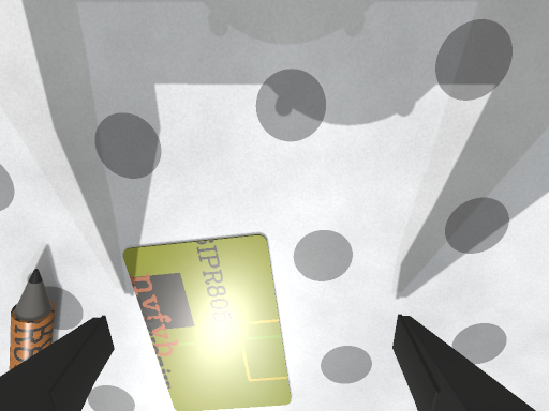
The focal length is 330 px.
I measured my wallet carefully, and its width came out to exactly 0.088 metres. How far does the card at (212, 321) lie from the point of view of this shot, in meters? Maybe 0.13 metres.
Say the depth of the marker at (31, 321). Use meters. It's about 0.118 metres away.
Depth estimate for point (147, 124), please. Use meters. 0.103 metres.
